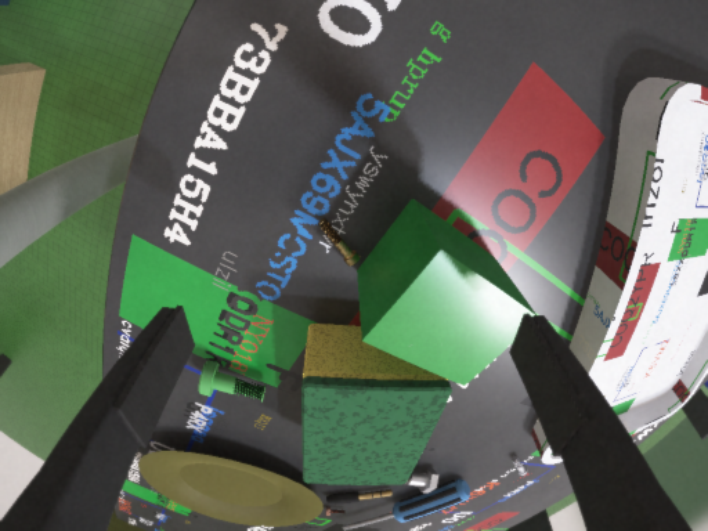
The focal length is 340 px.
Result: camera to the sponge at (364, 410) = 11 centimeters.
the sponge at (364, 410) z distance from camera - 11 centimeters
